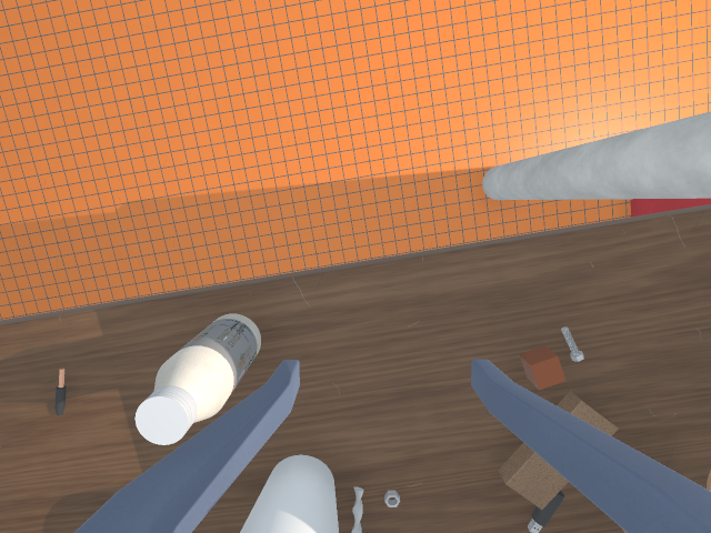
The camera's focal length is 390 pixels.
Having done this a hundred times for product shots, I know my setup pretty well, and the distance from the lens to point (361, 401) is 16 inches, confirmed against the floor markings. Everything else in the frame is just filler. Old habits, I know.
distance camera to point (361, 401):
16 inches
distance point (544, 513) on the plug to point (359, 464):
7.9 inches
